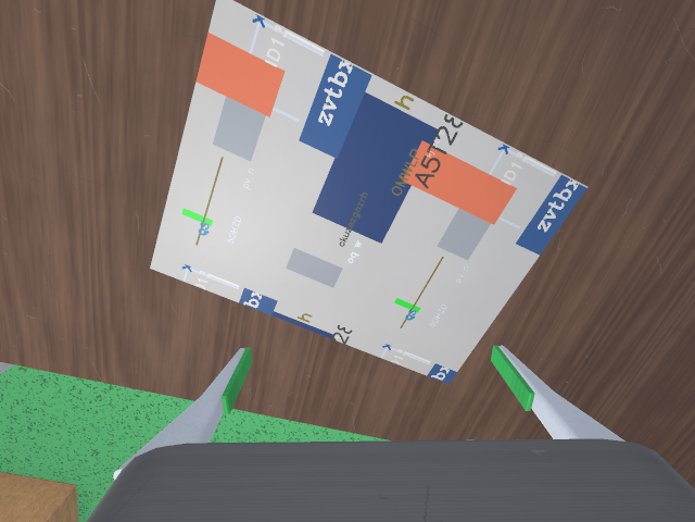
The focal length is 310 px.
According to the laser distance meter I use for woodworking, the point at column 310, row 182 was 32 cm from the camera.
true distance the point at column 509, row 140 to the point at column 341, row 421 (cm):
40.7
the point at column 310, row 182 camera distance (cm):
32
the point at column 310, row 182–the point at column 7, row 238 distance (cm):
34.9
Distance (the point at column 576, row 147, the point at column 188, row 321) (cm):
47.2
